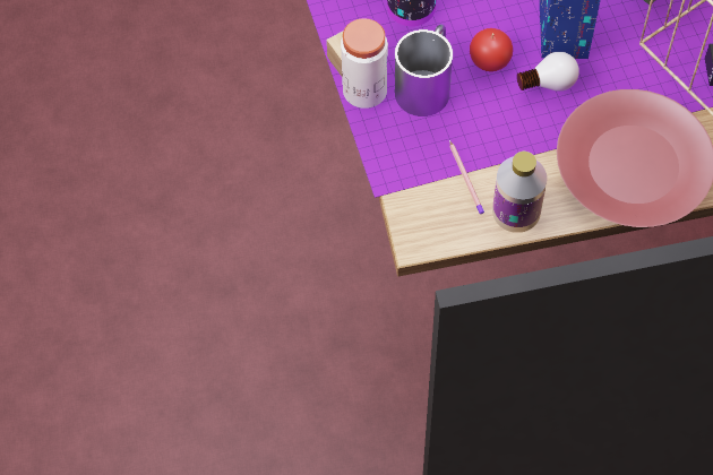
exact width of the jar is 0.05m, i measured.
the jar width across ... 0.05m
